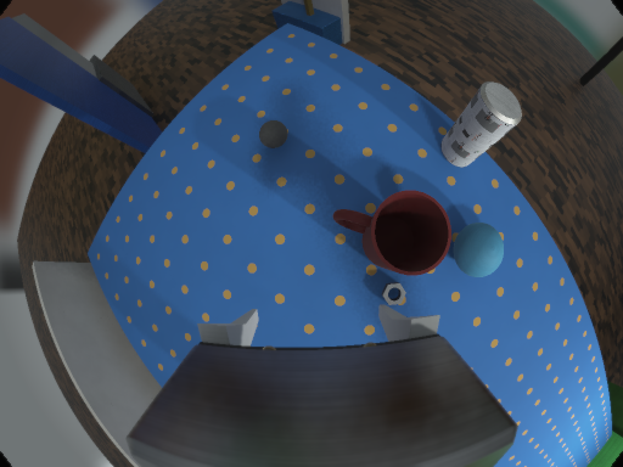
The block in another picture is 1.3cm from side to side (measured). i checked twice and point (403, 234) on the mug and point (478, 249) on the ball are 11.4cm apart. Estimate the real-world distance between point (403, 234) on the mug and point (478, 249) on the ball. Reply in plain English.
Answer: Straight-line distance, point (403, 234) on the mug to point (478, 249) on the ball: 11.4cm.
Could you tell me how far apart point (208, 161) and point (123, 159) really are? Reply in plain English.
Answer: Going straight from point (208, 161) to point (123, 159) covers 210.8cm.
